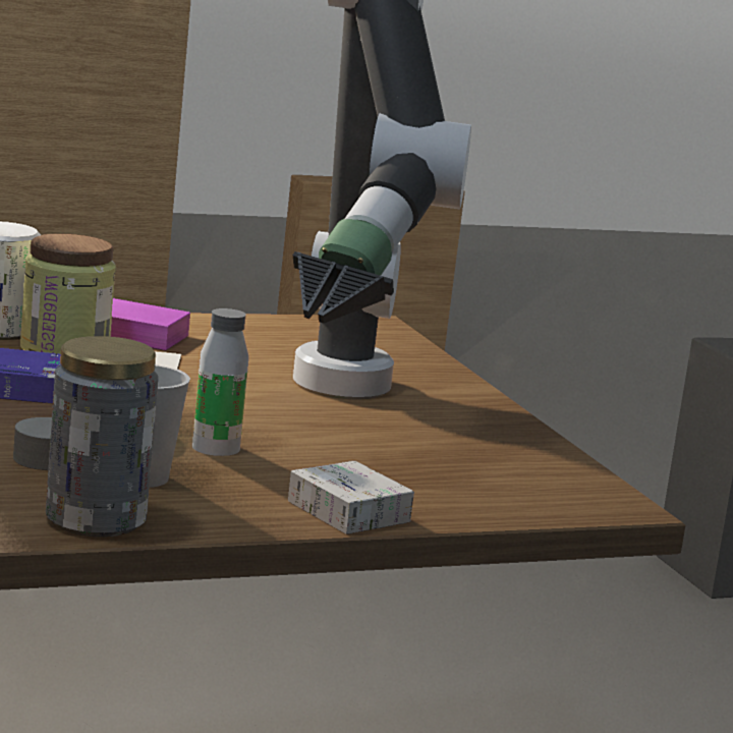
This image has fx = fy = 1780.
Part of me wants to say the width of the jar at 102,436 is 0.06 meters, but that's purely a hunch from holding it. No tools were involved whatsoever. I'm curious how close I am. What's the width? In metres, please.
Approximately 0.08 meters.
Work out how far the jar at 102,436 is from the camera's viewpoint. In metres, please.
Approximately 1.34 meters.
